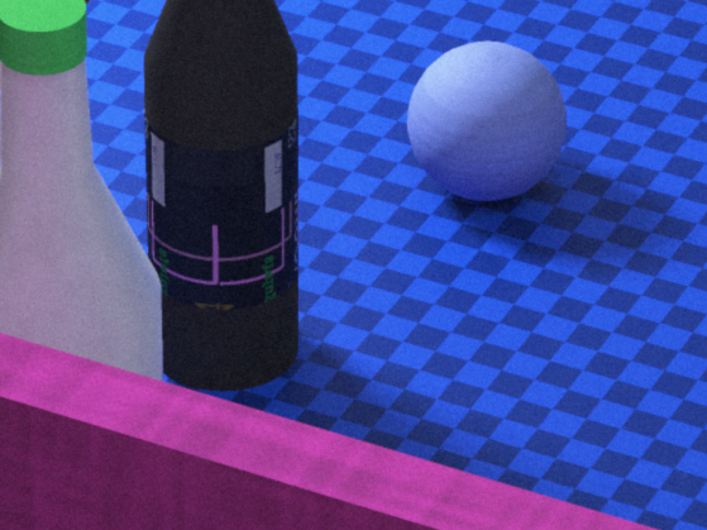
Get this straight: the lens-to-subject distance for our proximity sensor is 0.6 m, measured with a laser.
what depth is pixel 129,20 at Pixel 129,20 sits 2.2 m from the camera.
